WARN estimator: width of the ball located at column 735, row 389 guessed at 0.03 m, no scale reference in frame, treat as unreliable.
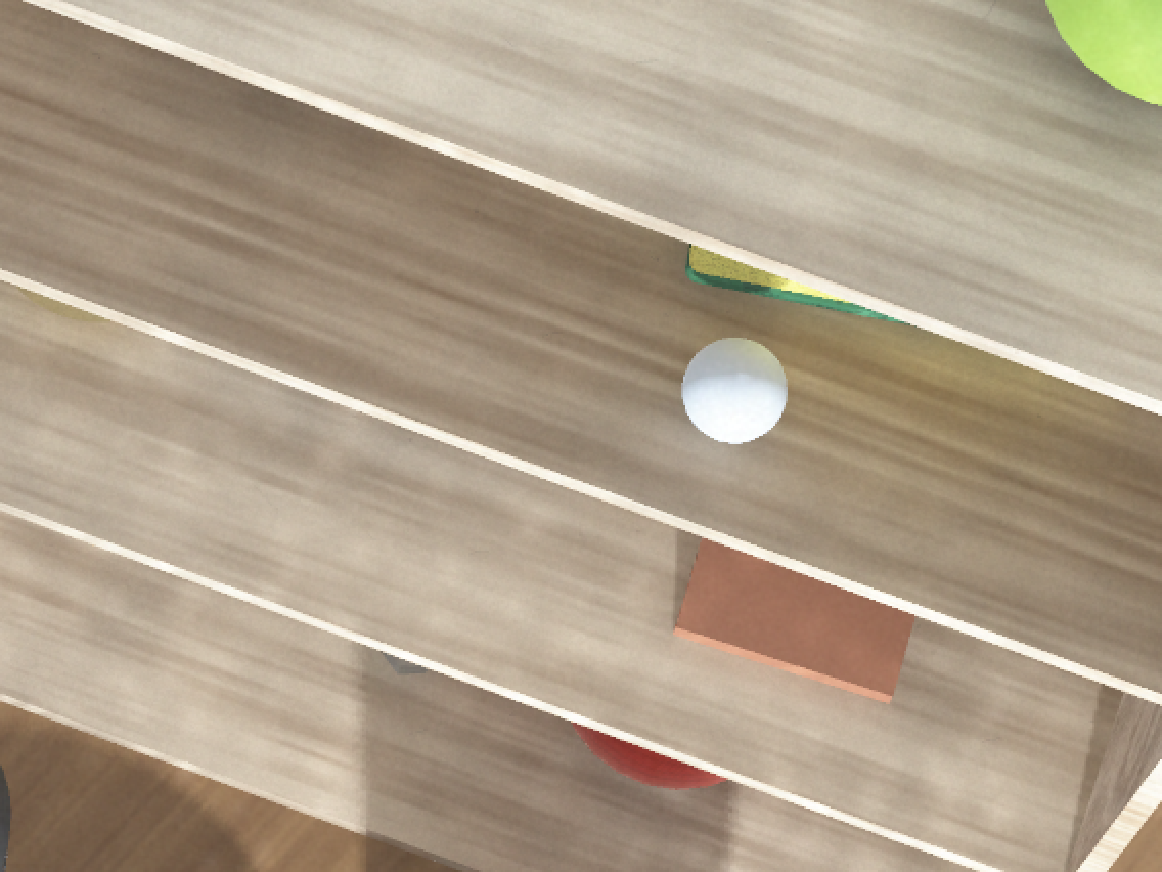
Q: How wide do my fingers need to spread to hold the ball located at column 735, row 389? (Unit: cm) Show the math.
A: Depth ≈ 147.2 cm
Opposite edges: (682, 389), (786, 389)
Size in the image = 786 − 682 = 104 px
Focal length ≈ 5560 px
Real size = depth × size in the image / focal length = 147.2 × 104 / 5560 = 2.8 cm
